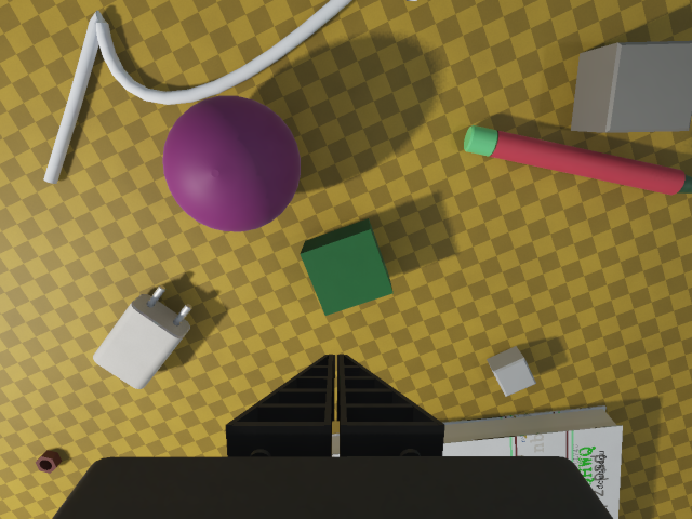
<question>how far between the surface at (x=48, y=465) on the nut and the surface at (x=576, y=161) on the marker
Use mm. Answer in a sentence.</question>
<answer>The Euclidean distance from the surface at (x=48, y=465) on the nut to the surface at (x=576, y=161) on the marker measures 396 mm.</answer>
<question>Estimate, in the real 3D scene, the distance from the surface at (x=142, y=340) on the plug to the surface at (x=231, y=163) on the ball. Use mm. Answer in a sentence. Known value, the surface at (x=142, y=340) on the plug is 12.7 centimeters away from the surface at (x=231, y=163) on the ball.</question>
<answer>The surface at (x=142, y=340) on the plug and the surface at (x=231, y=163) on the ball are 127 mm apart.</answer>
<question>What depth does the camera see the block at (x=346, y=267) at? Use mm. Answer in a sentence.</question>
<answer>In camera coordinates, the block at (x=346, y=267) has a depth of 234 mm.</answer>
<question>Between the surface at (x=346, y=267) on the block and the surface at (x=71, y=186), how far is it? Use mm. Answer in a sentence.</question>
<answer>The distance from the surface at (x=346, y=267) on the block to the surface at (x=71, y=186) is 156 mm.</answer>
